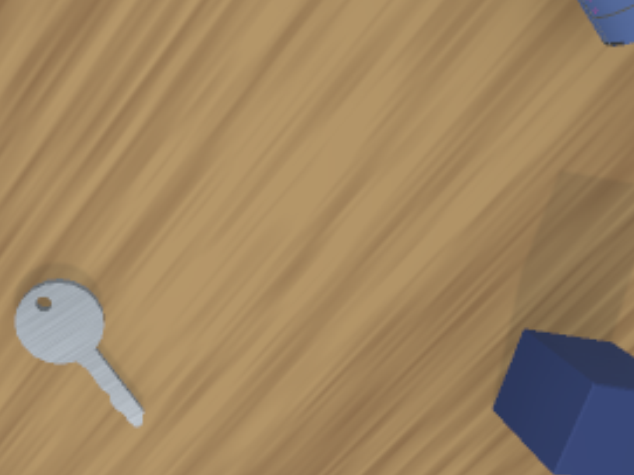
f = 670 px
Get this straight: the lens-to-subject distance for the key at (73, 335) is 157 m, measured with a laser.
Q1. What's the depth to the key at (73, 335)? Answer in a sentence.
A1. I think there's been a mix-up: it looks like 157 millimeters, not 157 m.

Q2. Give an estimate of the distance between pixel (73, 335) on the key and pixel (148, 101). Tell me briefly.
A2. Around 60 millimeters, point to point.

